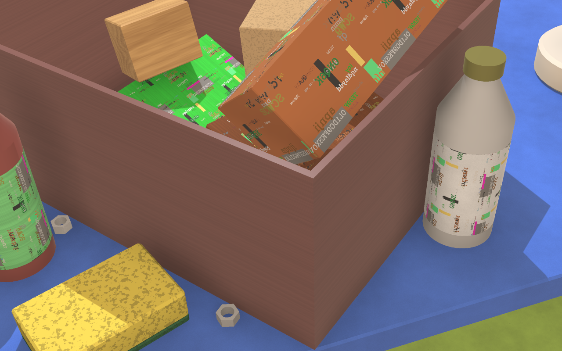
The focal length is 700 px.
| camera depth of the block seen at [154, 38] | 68 cm |
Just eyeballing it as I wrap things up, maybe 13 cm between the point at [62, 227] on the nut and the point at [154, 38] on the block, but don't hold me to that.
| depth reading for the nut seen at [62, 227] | 63.6 cm |
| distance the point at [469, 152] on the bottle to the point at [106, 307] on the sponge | 30.1 cm |
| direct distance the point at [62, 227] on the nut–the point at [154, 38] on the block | 19.9 cm |
